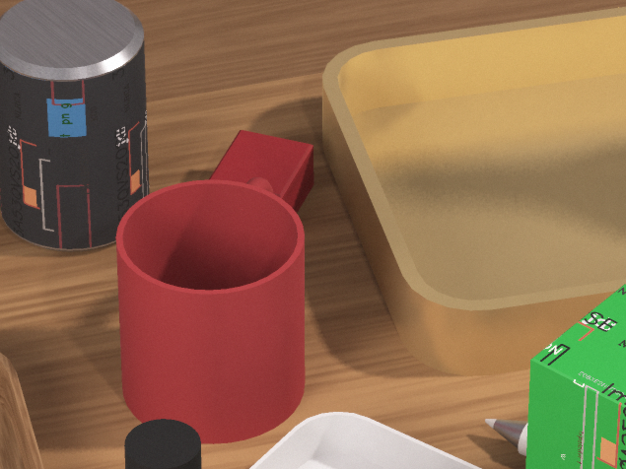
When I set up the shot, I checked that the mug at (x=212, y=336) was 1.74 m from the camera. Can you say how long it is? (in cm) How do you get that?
Depth = 174.0 cm, as given
Edges: (207, 180), (218, 442)
Size in pixels = √((218 − 207)² + (442 − 180)²) = 262 px
Focal length ≈ 3770 px
Real size = depth × size in pixels / focal length = 174.0 × 262 / 3770 = 12.1 cm
